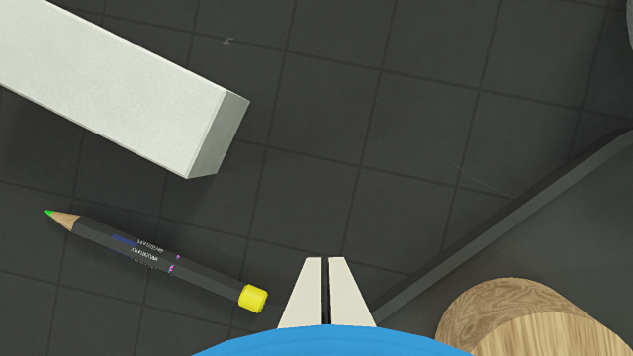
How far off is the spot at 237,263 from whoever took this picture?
Approximately 180 mm

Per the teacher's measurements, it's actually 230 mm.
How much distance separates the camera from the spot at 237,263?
230 mm

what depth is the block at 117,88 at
Approximately 184 mm

